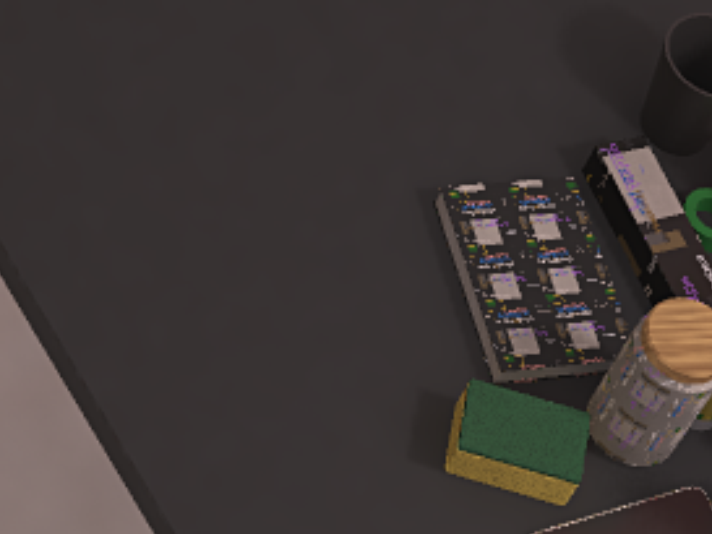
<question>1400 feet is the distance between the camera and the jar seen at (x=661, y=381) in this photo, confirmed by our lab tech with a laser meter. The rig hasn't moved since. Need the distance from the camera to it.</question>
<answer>That 1400 feet doesn't fit this picture. I'd estimate 7.6 feet.</answer>
